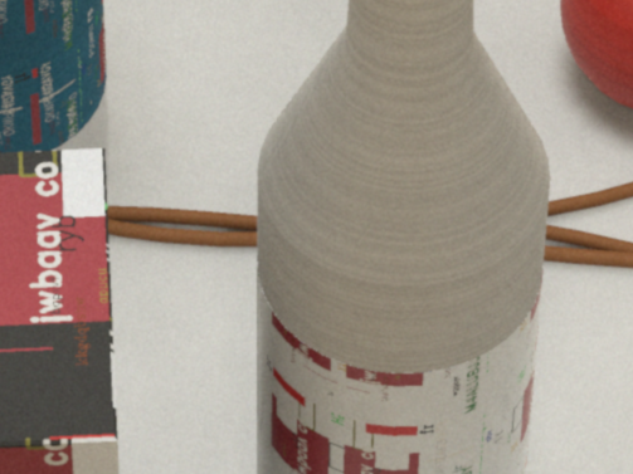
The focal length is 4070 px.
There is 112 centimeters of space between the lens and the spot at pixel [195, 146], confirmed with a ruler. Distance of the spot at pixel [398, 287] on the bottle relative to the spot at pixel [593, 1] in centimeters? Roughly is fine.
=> 23 centimeters
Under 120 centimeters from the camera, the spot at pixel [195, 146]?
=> yes
